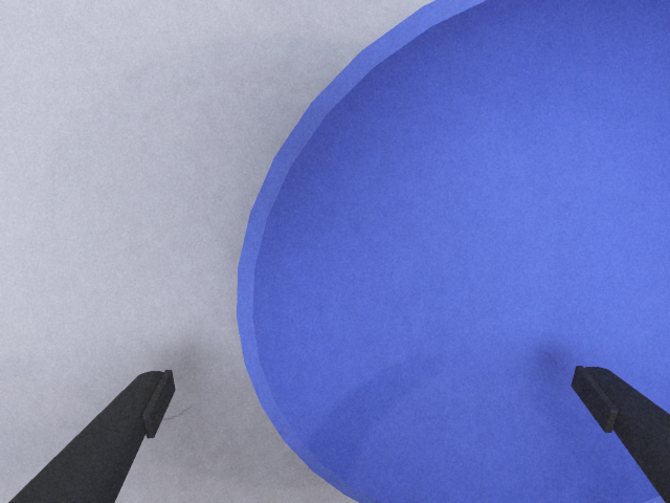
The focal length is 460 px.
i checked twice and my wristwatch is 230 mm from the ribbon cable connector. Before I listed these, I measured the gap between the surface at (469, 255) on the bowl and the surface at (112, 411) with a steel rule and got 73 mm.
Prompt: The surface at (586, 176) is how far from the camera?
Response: 90 mm.

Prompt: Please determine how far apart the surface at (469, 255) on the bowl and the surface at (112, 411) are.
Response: Using the given value, 73 mm.

